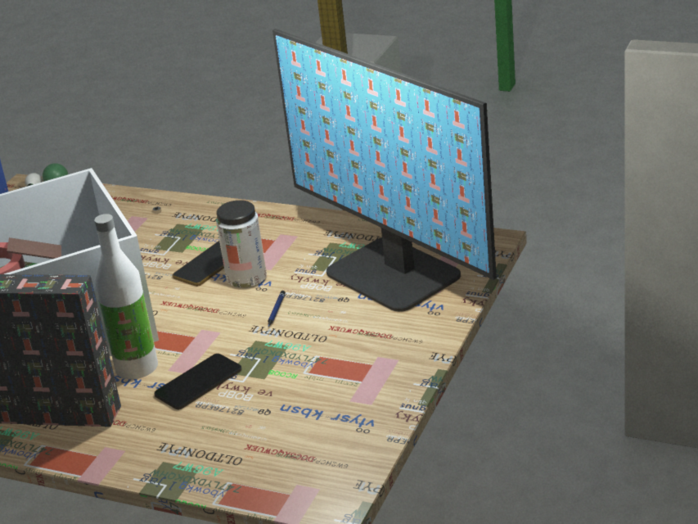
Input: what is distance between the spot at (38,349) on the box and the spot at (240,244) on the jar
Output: That's roughly 0.5 meters.
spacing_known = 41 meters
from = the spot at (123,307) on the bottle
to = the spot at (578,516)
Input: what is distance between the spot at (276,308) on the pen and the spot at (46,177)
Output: They're about 0.8 meters apart.
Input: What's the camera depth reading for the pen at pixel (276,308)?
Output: About 2.6 meters from the camera.
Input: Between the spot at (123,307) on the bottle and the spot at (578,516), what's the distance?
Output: Roughly 1.2 meters. The 41 meters figure must have the wrong number or unit.
